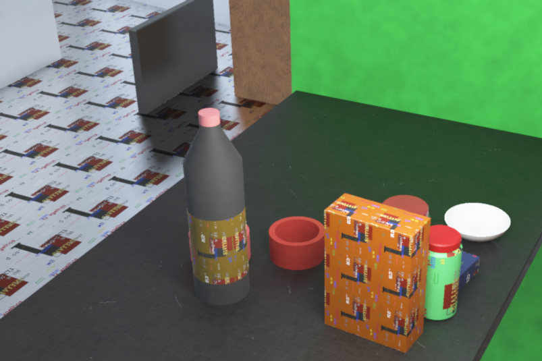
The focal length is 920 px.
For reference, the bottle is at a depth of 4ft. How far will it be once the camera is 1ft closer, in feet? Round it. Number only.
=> 3
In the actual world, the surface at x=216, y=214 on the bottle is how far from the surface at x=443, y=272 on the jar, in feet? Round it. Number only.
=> 1
